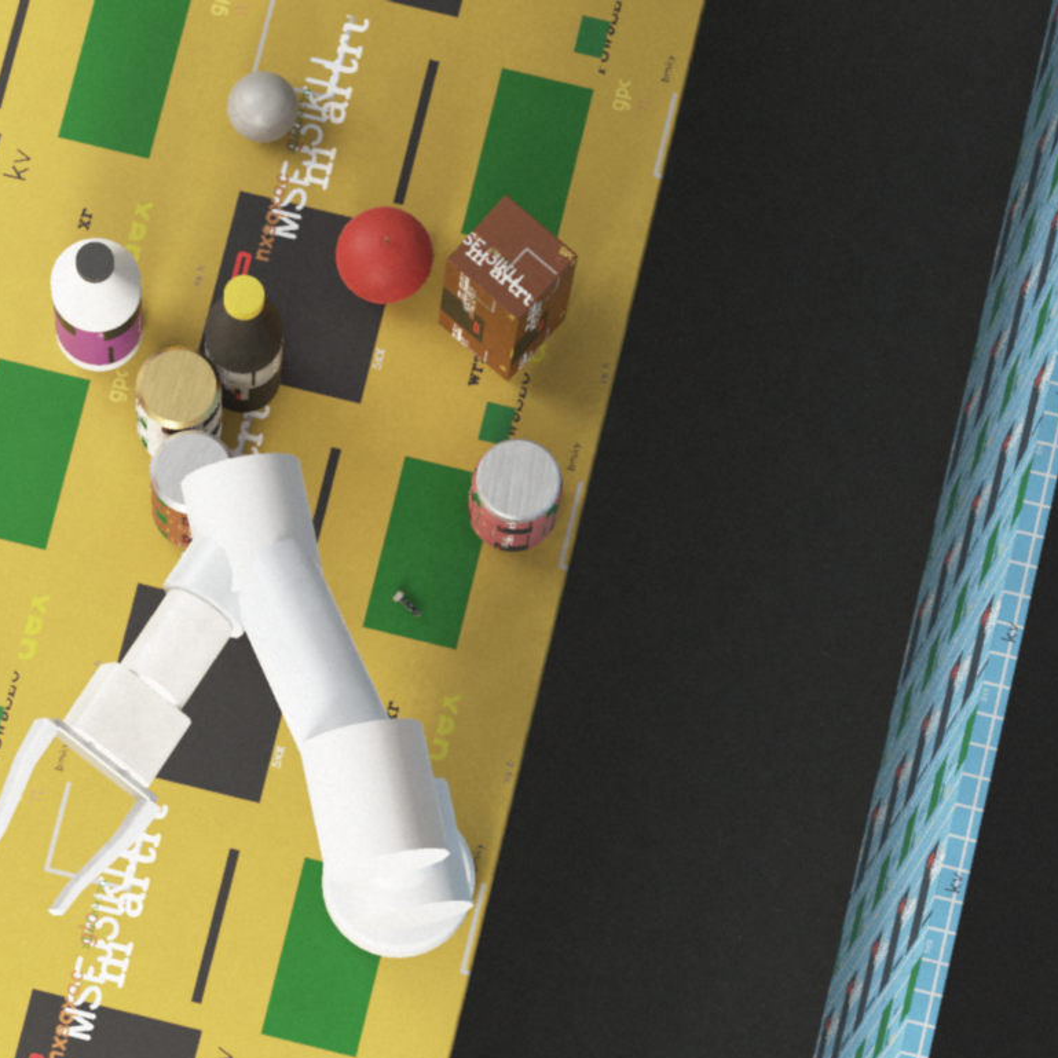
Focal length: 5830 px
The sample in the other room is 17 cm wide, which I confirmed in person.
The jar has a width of 7 cm.
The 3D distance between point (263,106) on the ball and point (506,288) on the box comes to 29 cm.
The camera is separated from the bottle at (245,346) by 445 cm.
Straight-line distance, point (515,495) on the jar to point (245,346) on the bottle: 24 cm.
